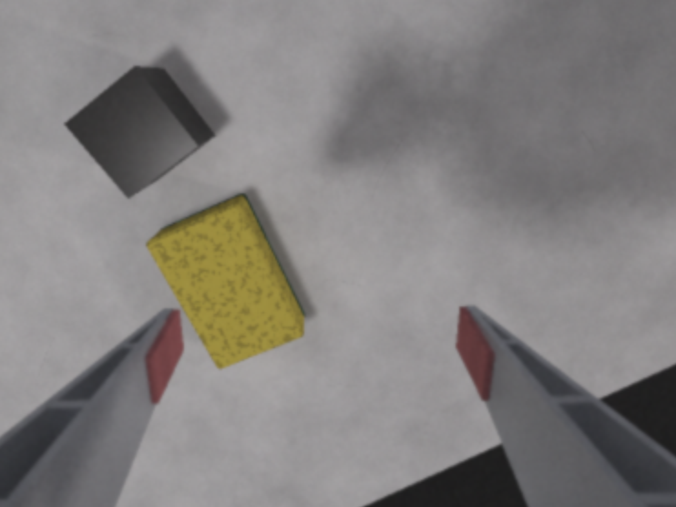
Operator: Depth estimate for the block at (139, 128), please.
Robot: 23.8 centimetres.
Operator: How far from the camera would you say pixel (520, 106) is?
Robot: 29.2 centimetres.
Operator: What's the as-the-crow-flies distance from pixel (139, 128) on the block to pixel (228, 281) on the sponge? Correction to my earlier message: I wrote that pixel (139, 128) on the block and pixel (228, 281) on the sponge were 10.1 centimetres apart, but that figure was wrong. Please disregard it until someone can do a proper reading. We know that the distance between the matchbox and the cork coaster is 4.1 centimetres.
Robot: 10.3 centimetres.
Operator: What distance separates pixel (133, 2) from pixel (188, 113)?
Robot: 7.2 centimetres.
